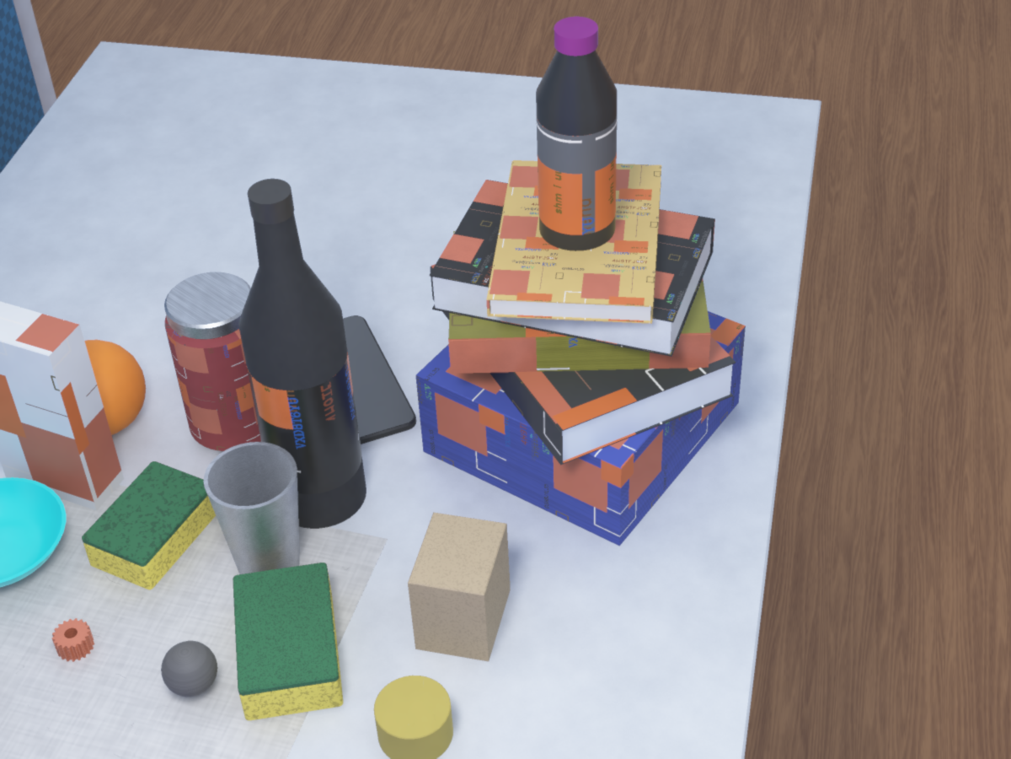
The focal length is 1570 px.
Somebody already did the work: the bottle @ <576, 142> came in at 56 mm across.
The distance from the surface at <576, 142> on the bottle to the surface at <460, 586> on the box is 322 mm.
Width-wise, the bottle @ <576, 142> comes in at 56 mm.
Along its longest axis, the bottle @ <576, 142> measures 175 mm.
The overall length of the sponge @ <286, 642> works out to 112 mm.
